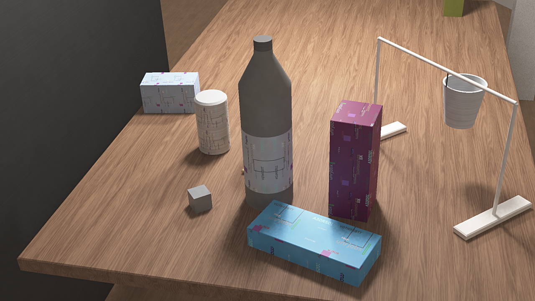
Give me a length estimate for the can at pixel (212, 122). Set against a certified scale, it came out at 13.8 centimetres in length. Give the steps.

True span ≈ 13.8 cm (your figure)
There's nothing to calculate: the length is 13.8 cm.
